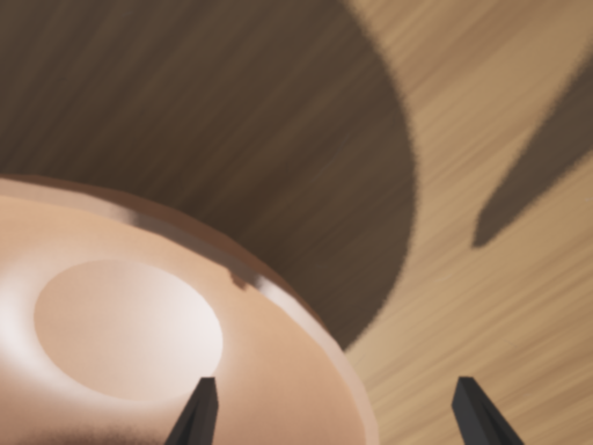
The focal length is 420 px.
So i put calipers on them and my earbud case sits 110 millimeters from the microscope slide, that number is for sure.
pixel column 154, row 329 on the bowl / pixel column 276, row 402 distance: 48 millimeters
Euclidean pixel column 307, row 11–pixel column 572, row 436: 193 millimeters
